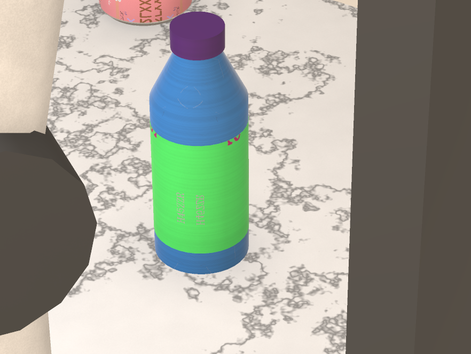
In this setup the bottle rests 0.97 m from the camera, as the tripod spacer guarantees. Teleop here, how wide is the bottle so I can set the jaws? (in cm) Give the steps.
Depth ≈ 97.0 cm (from the question)
Edge pixels: (150, 143), (248, 141)
Apparent size = sqrt((248 - 150)^2 + (143 - 141)^2) = 98 px
Focal length ≈ 1890 px
Actual size = depth * apparent size / focal length = 97.0 * 98 / 1890 = 5.0 cm
